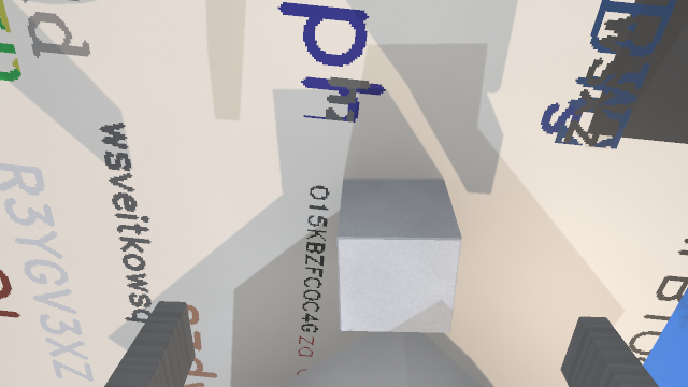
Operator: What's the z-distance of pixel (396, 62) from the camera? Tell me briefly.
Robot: The camera sees pixel (396, 62) at a depth of 12.4 cm.
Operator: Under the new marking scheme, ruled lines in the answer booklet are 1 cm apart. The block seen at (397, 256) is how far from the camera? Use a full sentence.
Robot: The camera depth at the block seen at (397, 256) is 11.6 cm.
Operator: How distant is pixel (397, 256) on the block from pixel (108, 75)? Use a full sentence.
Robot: The straight-line distance between pixel (397, 256) on the block and pixel (108, 75) is 9.3 cm.
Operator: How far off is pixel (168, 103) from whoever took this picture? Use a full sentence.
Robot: Seen from the camera, pixel (168, 103) lies at a depth of 13.3 cm.
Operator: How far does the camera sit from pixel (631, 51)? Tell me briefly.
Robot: The camera depth at pixel (631, 51) is 12 cm.
